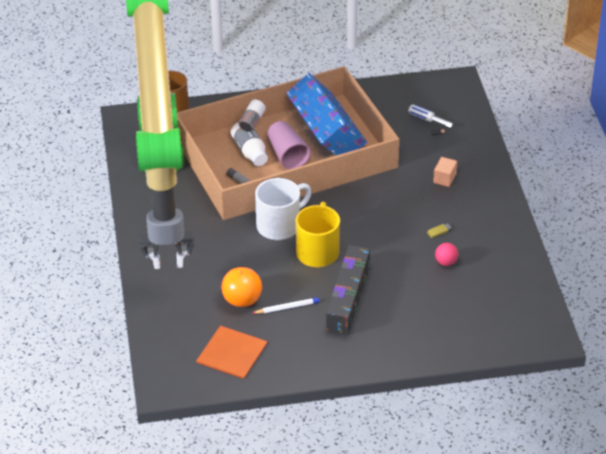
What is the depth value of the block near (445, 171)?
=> 3.43 m
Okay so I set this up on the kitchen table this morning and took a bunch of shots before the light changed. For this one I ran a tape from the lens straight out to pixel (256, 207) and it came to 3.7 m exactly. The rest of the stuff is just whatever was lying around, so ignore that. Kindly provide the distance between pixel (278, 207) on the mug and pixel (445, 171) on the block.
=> 0.4 m
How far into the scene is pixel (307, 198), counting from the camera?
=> 3.67 m
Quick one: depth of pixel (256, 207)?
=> 3.7 m
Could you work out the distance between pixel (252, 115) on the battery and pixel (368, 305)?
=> 0.56 m
